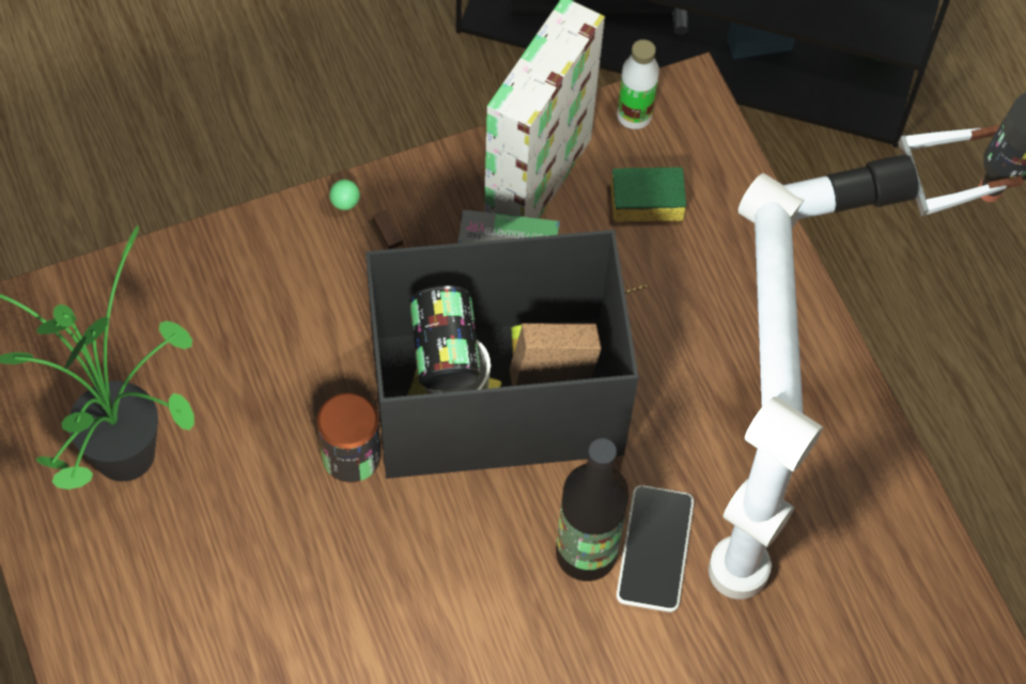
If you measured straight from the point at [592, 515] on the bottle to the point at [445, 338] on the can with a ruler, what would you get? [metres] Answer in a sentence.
They're about 0.28 m apart.

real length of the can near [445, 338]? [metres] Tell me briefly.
Somewhere around 0.12 m.

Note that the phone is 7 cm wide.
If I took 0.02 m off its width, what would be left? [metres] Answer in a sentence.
That would be 0.05 m.

